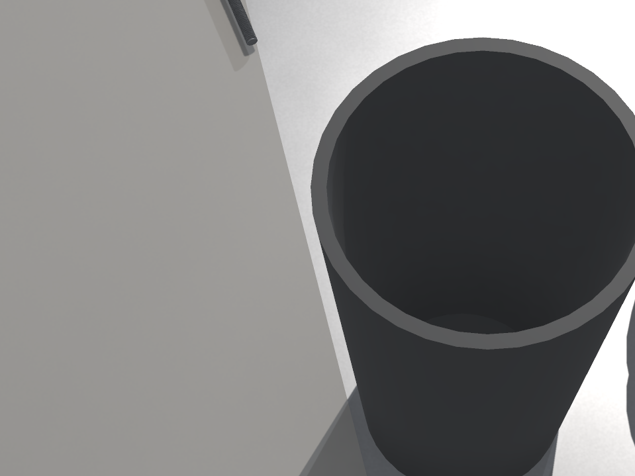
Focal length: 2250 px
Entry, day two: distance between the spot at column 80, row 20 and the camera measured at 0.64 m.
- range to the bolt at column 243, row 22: 0.633 m
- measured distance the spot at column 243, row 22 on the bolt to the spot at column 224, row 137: 0.035 m
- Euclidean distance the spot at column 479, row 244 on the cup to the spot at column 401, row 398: 0.064 m
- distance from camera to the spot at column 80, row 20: 0.64 m
